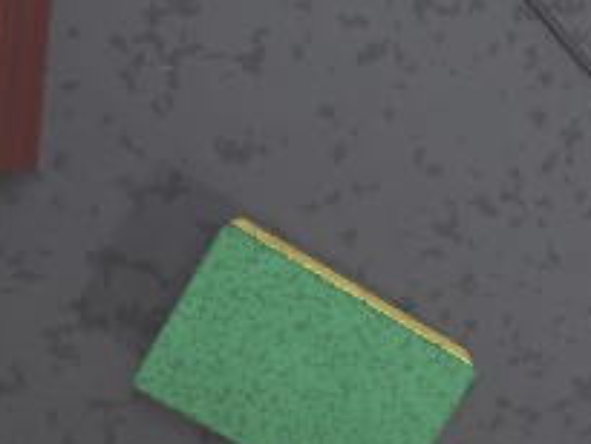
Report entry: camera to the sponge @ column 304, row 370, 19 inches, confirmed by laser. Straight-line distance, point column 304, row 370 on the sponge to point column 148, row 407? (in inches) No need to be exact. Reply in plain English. The straight-line distance between point column 304, row 370 on the sponge and point column 148, row 407 is 4 inches.
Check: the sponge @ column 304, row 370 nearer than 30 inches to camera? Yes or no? Yes
